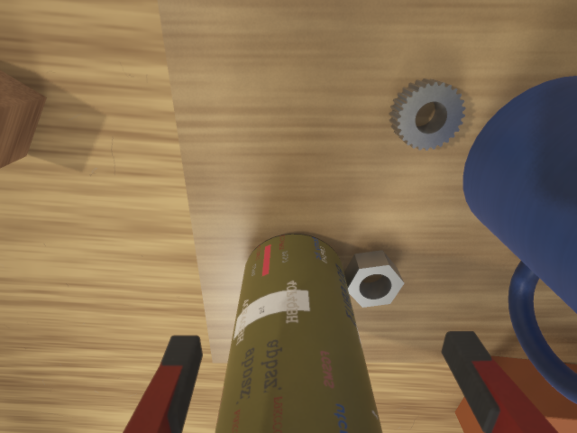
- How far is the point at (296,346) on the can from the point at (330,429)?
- 2.6 cm or so.
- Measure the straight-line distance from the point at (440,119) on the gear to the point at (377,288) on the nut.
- Roughly 9.2 cm in a straight line.
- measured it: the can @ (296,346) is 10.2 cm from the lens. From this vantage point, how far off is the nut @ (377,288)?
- 17.5 cm from the camera.
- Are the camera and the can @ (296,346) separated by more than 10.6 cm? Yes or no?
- no
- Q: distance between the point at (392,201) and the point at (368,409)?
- 9.2 cm
